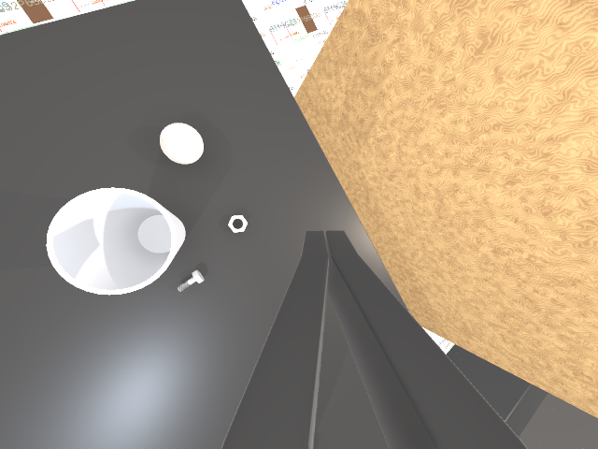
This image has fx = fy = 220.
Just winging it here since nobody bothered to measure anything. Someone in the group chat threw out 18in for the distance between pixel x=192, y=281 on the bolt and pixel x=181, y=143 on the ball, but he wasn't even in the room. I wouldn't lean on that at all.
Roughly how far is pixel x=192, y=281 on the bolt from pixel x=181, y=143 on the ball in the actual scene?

About 5.6in.

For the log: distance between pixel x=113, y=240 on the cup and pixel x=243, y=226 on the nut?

About 4.6in.

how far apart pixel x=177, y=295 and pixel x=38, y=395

About 5.5in.

